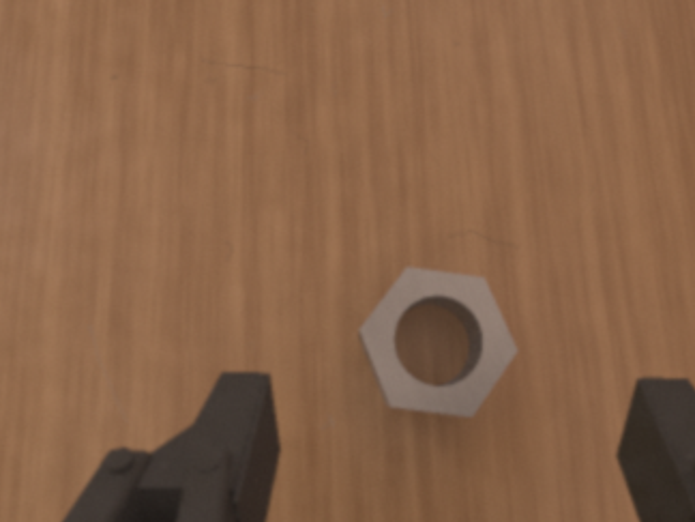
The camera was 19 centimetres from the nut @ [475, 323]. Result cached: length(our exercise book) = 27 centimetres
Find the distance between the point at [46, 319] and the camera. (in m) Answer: 0.206 m
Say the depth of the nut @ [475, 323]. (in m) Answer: 0.19 m
